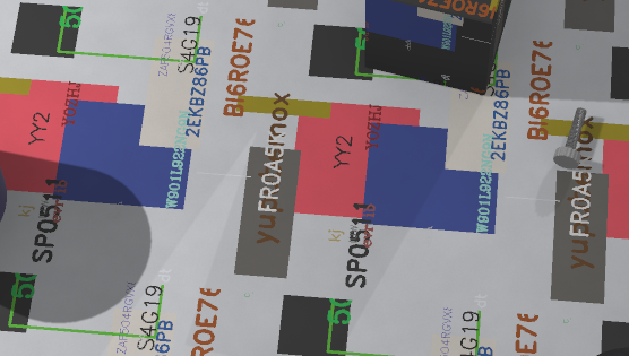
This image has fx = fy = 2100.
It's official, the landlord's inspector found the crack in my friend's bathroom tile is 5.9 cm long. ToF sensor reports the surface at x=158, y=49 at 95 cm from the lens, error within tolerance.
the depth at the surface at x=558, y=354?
87.8 cm
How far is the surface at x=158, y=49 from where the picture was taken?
95 cm
